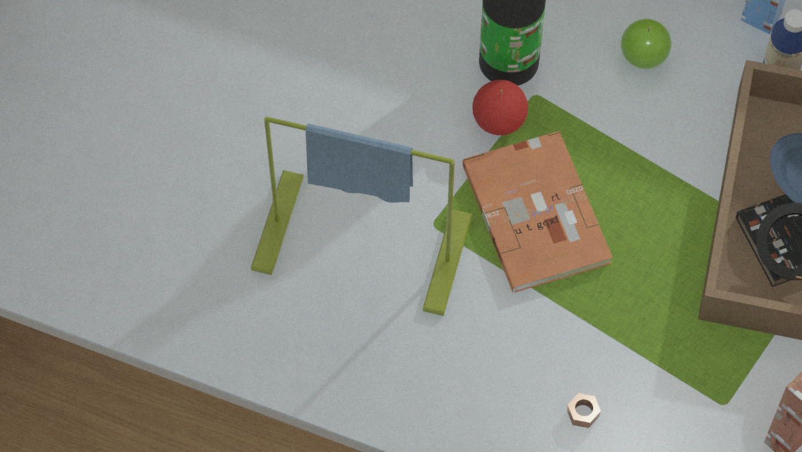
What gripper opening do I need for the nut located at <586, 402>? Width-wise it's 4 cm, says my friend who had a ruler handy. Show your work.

True span = 4.0 cm (as stated)
So the width is 4.0 cm.
